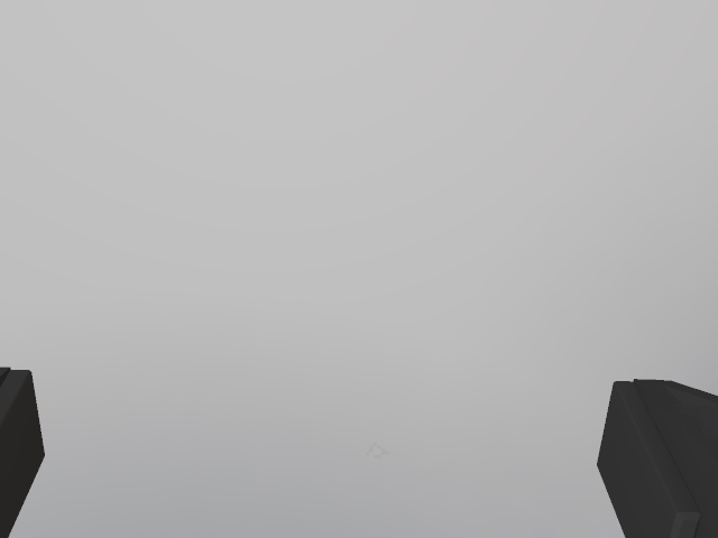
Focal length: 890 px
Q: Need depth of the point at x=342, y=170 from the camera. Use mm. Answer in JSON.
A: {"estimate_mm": 132}
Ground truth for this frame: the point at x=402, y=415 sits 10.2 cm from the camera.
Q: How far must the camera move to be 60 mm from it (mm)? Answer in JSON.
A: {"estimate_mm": 42}
